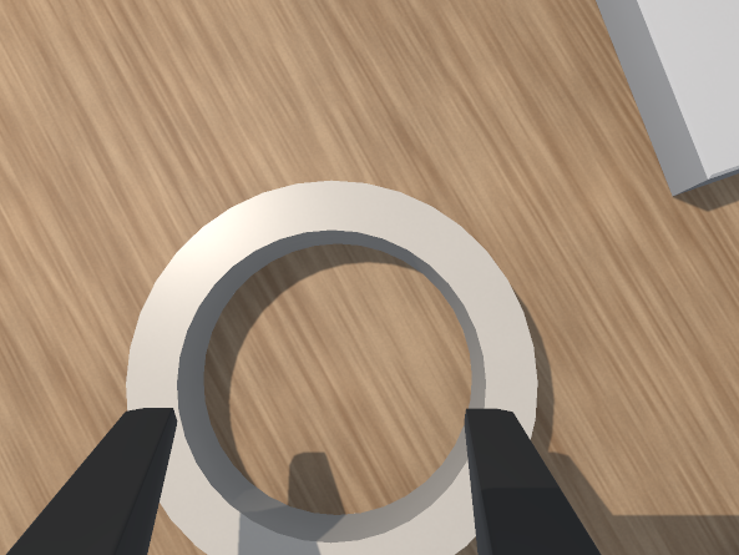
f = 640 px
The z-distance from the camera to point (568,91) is 18.8 centimetres.
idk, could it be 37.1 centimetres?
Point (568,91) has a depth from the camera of 18.8 centimetres.
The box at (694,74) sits 16.6 centimetres from the camera.
